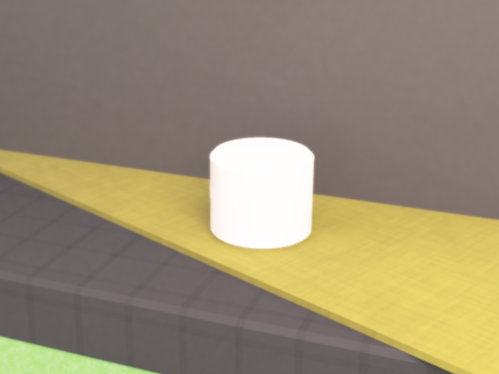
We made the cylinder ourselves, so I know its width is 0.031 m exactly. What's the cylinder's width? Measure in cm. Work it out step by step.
Actual size: about 3.1 cm, as given
So the width is 3.1 cm.
